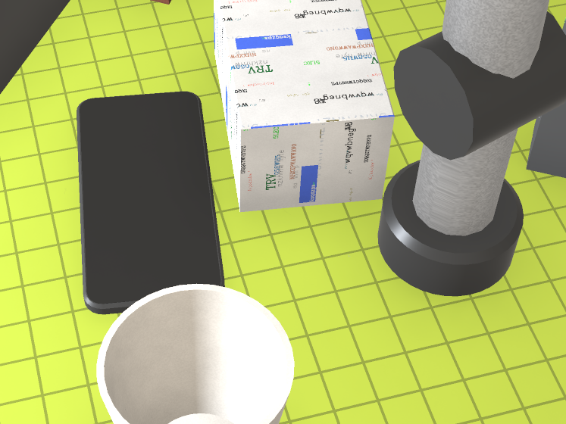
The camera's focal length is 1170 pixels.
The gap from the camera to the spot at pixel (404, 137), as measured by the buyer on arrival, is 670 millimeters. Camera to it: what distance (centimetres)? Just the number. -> 67
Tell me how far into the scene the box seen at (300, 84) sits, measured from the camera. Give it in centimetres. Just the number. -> 60
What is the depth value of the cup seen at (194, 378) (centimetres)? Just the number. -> 53
